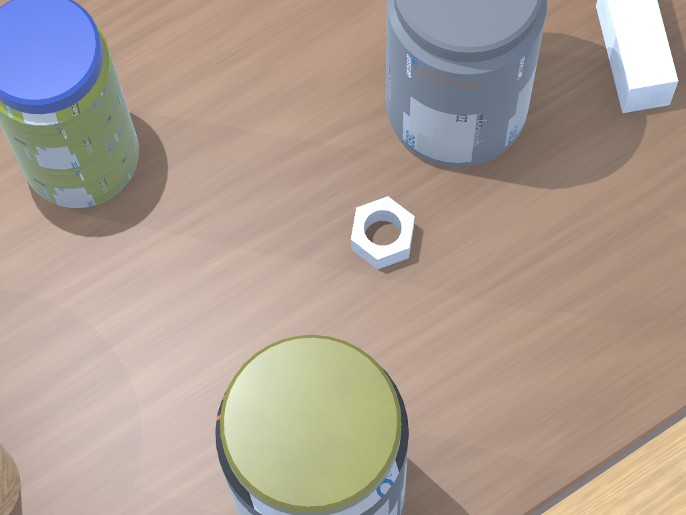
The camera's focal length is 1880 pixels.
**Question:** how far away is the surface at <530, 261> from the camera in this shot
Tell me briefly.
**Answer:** I'd estimate 1.028 m.

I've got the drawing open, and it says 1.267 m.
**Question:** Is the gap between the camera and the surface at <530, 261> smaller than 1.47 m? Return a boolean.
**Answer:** true

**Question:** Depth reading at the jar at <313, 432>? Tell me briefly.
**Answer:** 1.041 m from the camera.

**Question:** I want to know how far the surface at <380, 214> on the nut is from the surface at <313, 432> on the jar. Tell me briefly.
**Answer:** Straight line: 0.261 m.

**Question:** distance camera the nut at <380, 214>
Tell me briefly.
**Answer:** Depth: 1.266 m.

